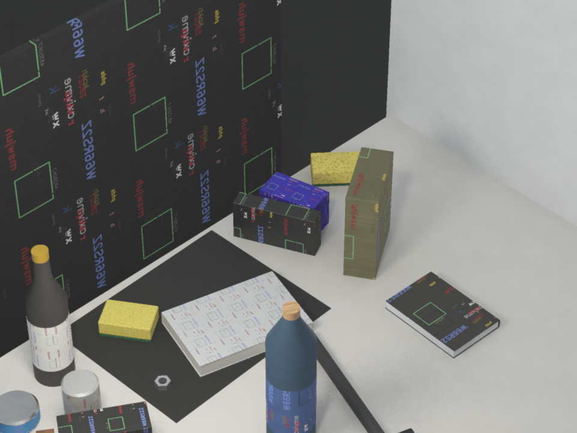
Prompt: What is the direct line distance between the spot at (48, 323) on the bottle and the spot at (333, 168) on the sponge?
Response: 0.78 m

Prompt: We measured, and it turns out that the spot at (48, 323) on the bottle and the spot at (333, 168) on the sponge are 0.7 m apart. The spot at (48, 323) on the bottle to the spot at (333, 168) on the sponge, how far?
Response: 0.7 m

